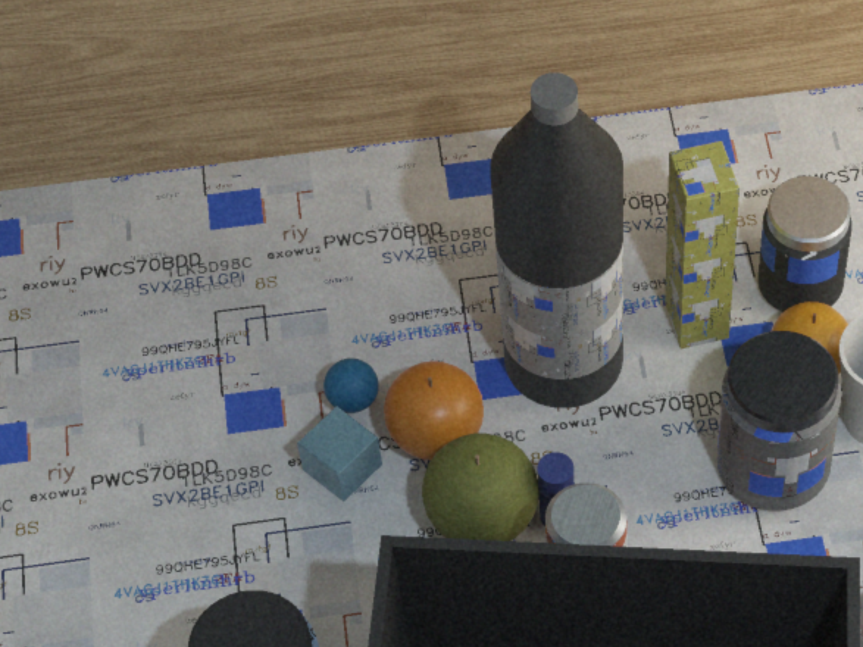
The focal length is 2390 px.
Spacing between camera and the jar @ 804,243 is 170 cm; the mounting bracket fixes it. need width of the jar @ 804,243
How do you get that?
Distance from the camera ~ 170.0 cm (as stated)
Opposite edges: (762, 240), (848, 248)
Apparent size = sqrt((848 - 762)**2 + (248 - 240)**2) = 86 px
Physical size = distance from the camera * apparent size / focal length = 170.0 * 86 / 2390 = 6.1 cm
